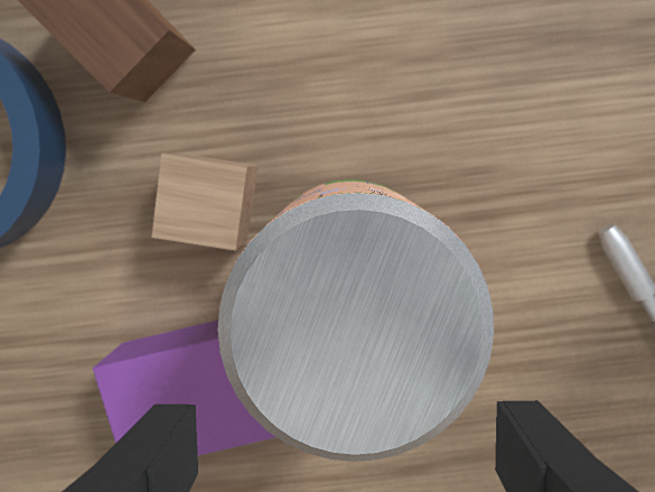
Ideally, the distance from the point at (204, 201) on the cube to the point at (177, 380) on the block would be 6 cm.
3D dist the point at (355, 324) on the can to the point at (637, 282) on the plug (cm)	16
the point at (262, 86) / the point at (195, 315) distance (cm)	10
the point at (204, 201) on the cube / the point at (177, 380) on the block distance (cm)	7
